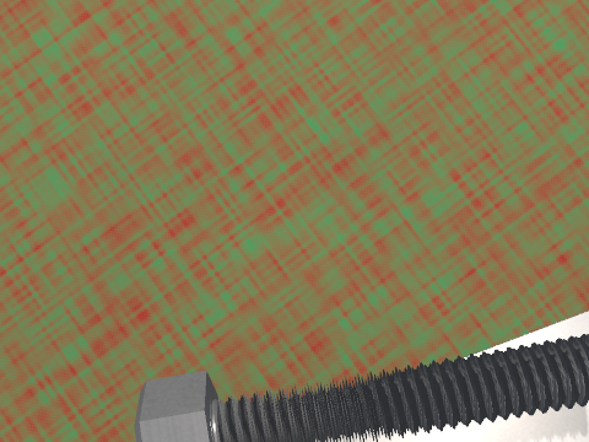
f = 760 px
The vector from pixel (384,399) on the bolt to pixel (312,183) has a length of 0.057 meters.
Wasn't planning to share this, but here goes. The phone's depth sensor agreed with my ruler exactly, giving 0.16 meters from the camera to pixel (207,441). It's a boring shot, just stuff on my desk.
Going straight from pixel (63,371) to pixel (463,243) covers 0.105 meters.
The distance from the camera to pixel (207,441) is 0.16 meters.
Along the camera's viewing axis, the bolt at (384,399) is 0.166 meters out.
